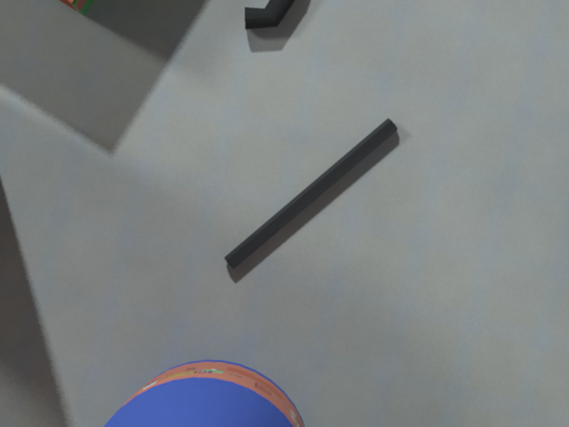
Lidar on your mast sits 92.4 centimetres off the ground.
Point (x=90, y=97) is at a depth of 68.3 centimetres.
